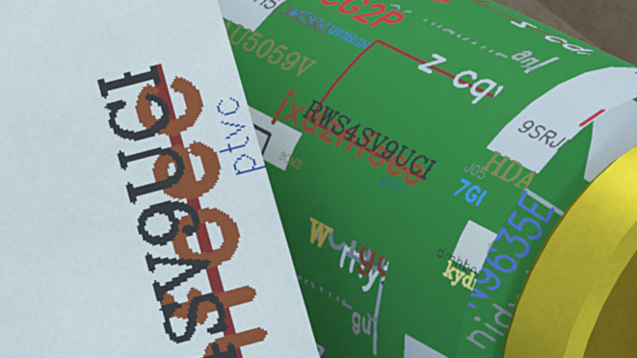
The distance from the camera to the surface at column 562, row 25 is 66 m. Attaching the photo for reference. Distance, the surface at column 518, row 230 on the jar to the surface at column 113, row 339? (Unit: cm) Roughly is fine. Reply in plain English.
Looks like 6 centimetres.

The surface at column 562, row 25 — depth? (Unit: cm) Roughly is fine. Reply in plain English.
I think there's been a mix-up: it looks like 66 centimetres, not 66 m.

